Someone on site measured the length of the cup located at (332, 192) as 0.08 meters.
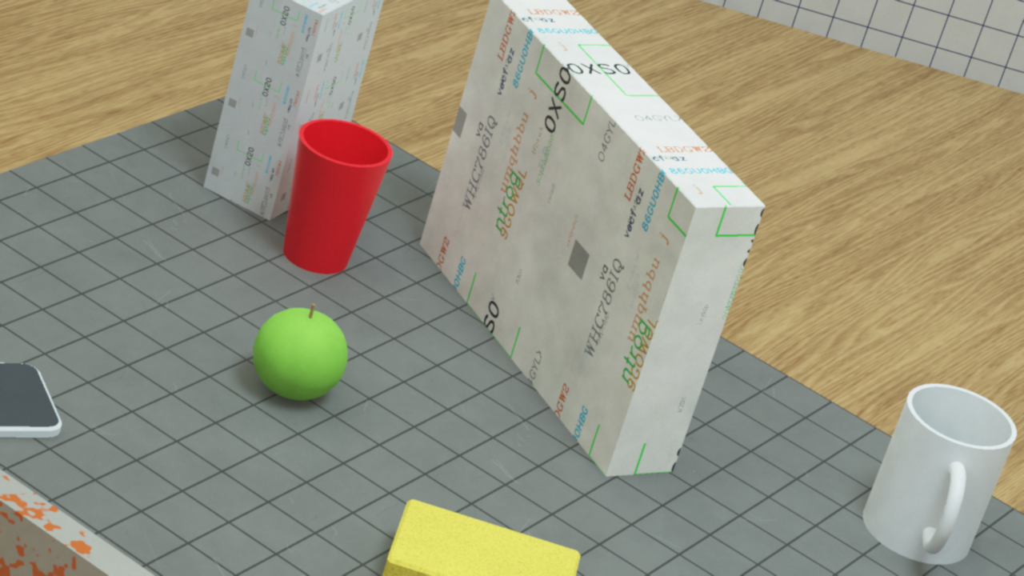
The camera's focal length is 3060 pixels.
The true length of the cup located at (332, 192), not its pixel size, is 0.08 meters.
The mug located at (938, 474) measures 0.05 meters across.
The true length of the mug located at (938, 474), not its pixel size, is 0.09 meters.
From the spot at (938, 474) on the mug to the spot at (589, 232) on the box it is 0.21 meters.
